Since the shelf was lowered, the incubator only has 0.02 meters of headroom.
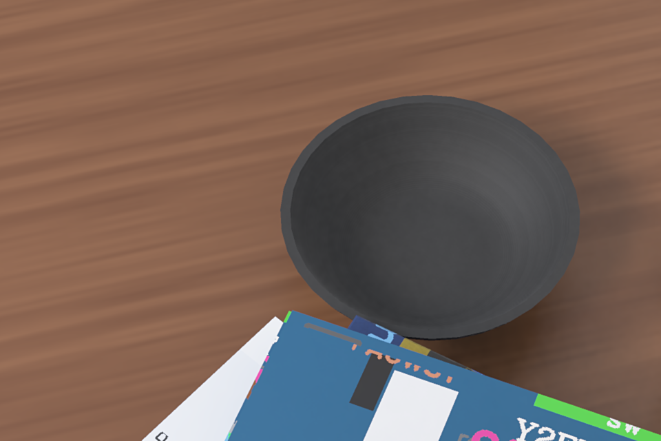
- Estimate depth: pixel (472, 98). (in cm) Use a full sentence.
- The z-distance from the camera to pixel (472, 98) is 55.5 cm.
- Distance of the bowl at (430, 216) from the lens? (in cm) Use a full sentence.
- The distance from the camera to the bowl at (430, 216) is 52.2 cm.
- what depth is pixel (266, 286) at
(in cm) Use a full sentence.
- Pixel (266, 286) has a depth from the camera of 51.2 cm.
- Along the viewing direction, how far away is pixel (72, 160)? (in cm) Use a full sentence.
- The camera is separated from pixel (72, 160) by 54.2 cm.
